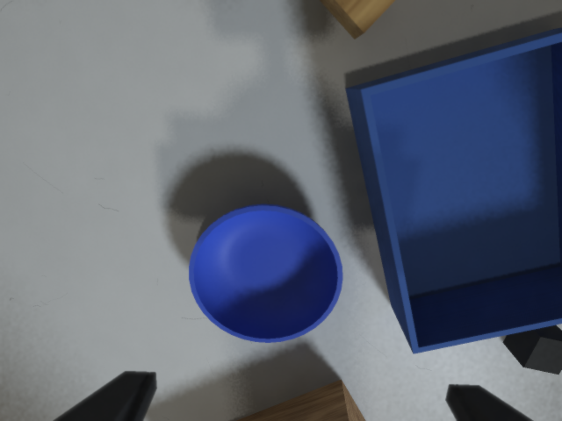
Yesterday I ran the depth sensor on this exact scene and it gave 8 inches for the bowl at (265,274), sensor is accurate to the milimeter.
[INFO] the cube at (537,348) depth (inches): 8
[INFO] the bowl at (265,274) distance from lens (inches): 8
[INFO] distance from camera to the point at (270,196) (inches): 8
